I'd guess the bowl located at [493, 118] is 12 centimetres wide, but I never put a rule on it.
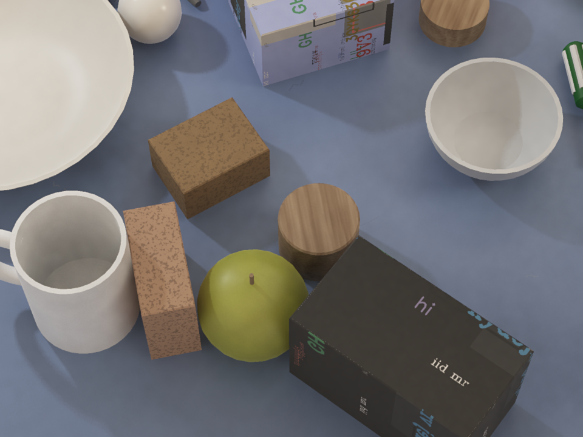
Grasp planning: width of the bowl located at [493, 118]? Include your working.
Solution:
Depth ≈ 90.7 cm
Endpoints: (426, 119), (562, 119)
Span in pixels = 562 − 426 = 136 px
Focal length ≈ 1440 px
Actual span = depth × span in pixels / focal length = 90.7 × 136 / 1440 = 8.6 cm
